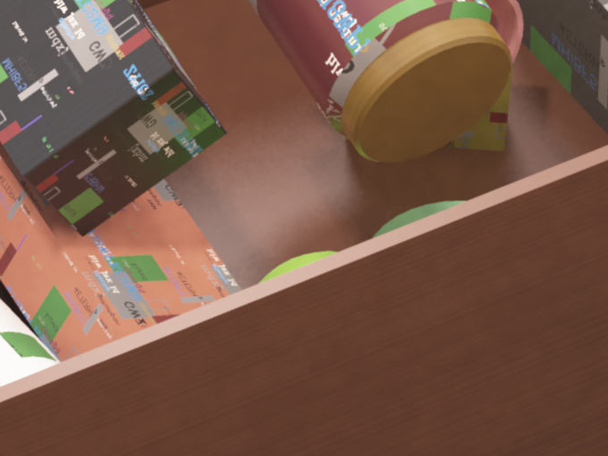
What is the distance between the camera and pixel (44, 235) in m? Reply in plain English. The camera is separated from pixel (44, 235) by 1.65 metres.
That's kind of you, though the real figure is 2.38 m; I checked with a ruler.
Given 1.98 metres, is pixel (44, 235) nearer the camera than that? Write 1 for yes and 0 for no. 0
